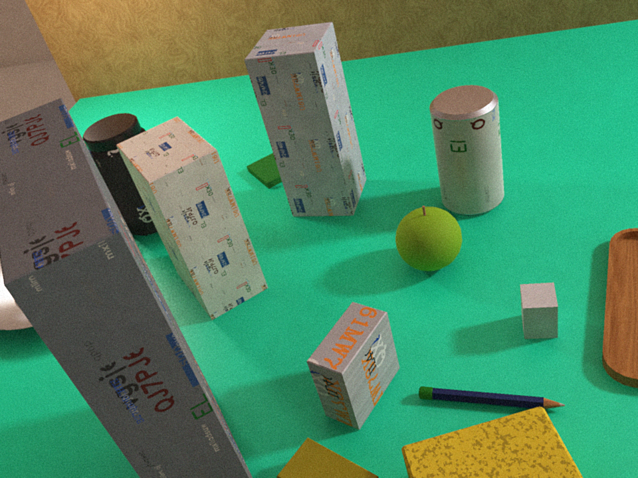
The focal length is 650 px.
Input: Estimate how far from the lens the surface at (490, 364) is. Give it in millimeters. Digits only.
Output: 538
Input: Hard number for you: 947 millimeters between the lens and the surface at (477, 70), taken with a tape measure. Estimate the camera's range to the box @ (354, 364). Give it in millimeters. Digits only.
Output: 487
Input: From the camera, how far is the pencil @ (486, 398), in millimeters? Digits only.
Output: 503
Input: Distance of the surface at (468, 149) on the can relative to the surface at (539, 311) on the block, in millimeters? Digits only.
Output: 185
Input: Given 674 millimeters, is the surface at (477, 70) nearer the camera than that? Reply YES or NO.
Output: NO.
